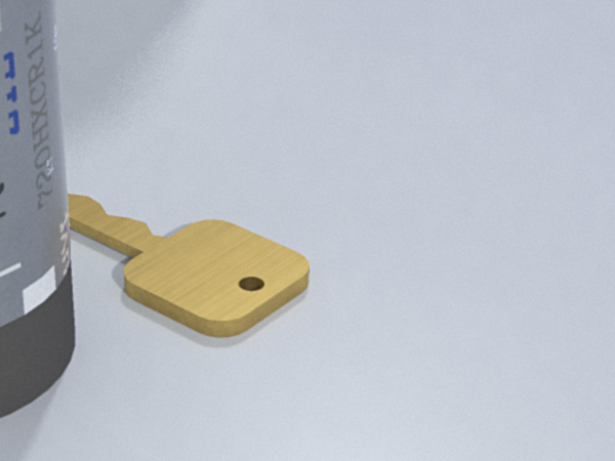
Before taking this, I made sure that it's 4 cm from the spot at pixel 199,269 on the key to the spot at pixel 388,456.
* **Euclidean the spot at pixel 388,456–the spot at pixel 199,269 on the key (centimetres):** 4
